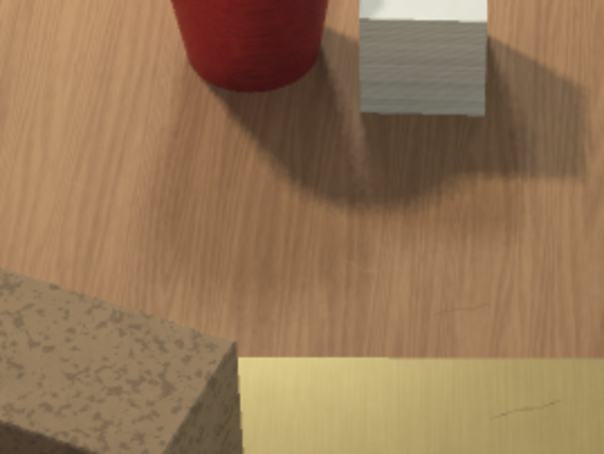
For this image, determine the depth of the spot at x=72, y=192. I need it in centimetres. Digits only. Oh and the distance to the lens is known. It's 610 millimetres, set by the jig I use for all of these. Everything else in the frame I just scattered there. 61
